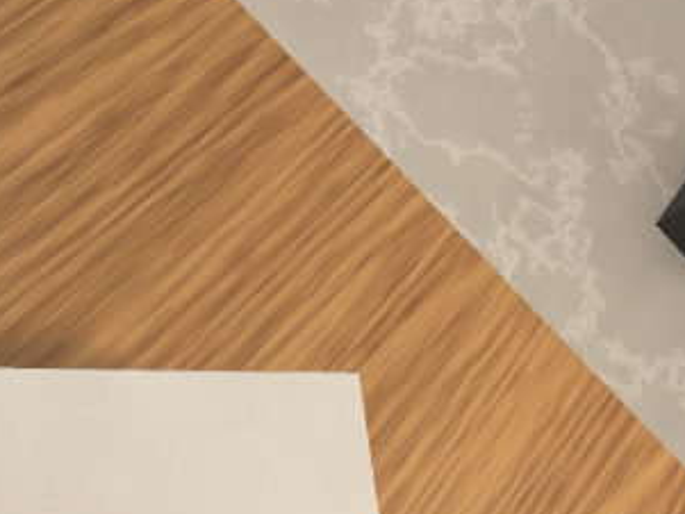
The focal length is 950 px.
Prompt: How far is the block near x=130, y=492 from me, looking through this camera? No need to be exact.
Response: 0.17 m

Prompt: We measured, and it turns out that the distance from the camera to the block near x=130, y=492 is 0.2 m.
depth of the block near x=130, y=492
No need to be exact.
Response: 0.2 m

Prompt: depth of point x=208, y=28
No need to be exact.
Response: 0.34 m

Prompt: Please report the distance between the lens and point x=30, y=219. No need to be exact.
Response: 0.28 m

